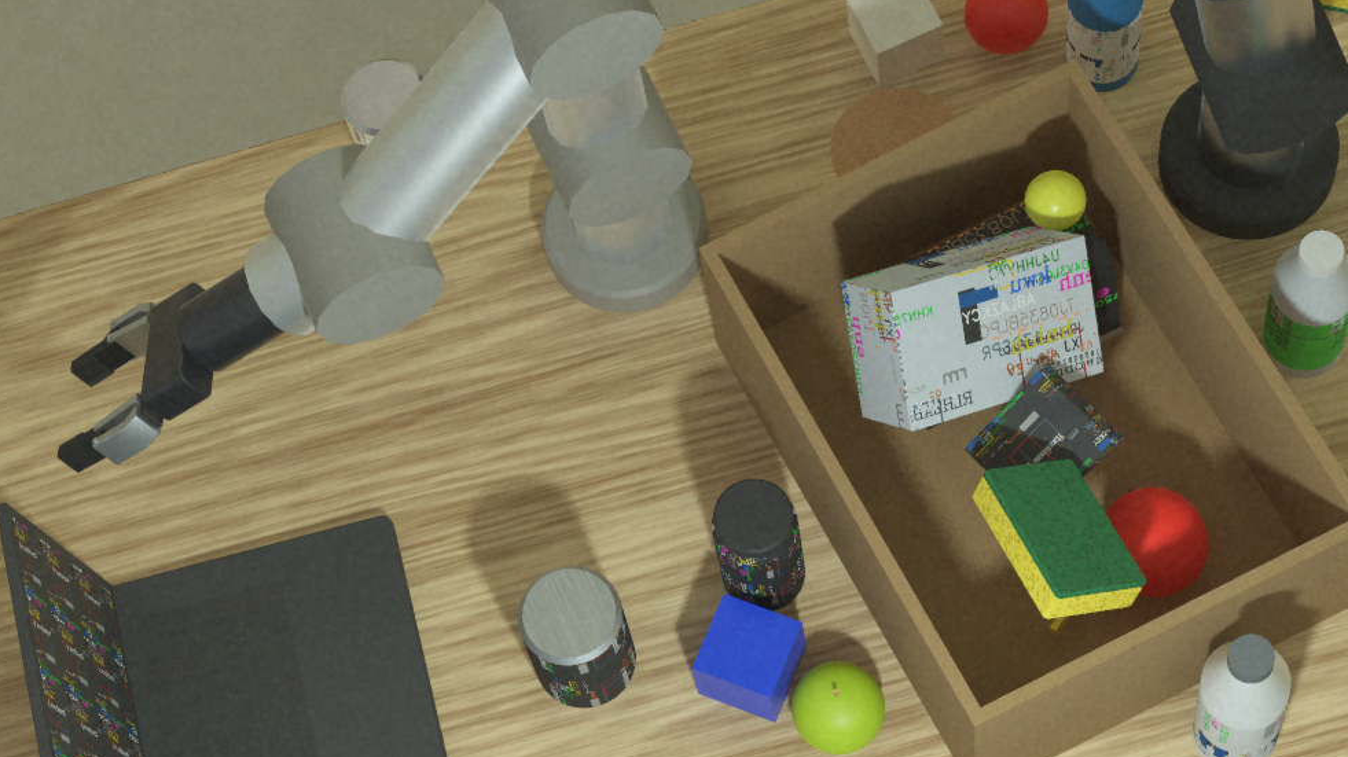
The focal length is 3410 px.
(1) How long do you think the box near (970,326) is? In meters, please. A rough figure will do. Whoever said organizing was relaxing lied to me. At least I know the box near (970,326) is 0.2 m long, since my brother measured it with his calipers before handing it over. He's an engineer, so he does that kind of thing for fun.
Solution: 0.2 m
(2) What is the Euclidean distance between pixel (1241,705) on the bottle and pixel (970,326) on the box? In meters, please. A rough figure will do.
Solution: 0.4 m
